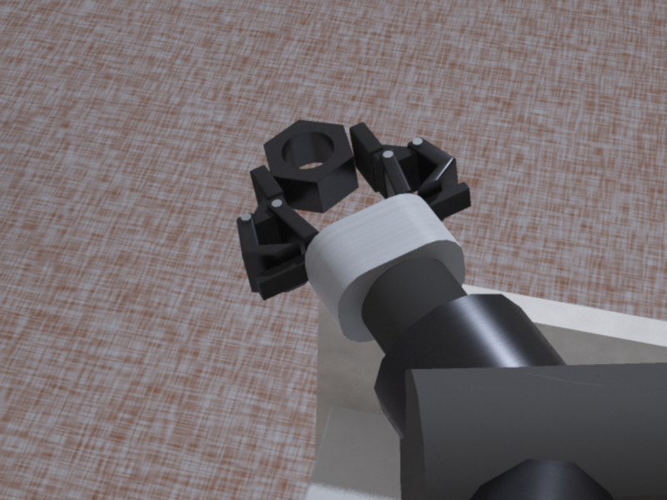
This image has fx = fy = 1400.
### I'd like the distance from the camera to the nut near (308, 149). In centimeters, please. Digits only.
66

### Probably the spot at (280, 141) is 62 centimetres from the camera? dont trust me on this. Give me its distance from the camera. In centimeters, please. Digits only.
64.9

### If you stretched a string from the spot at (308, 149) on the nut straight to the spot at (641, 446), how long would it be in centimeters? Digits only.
24.3

